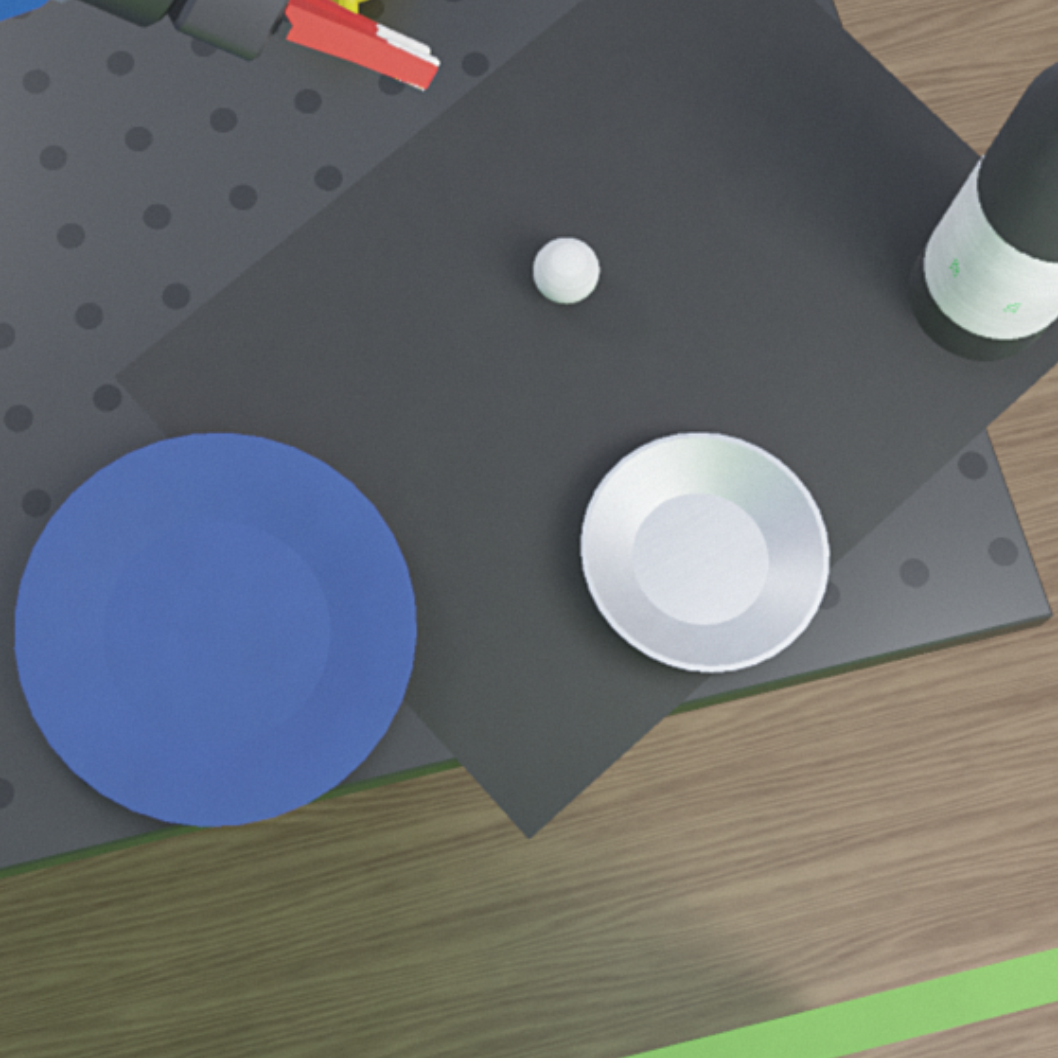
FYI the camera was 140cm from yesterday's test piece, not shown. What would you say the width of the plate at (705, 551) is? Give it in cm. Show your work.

Depth ~ 132.2 cm
Opposite edges: (583, 552), (828, 552)
Span in pixels = 828 - 583 = 245 px
Focal length ~ 2240 px
Actual span = depth * span in pixels / focal length = 132.2 * 245 / 2240 = 14.5 cm
